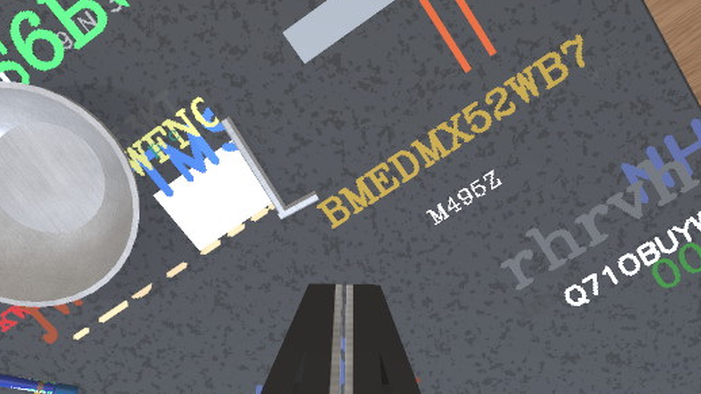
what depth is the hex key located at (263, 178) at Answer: about 365 millimetres
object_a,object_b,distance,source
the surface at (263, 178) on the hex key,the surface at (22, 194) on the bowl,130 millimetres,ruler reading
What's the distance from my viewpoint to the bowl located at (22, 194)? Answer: about 365 millimetres
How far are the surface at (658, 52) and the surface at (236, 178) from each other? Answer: about 228 millimetres
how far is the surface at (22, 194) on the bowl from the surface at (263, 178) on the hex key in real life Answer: 130 millimetres
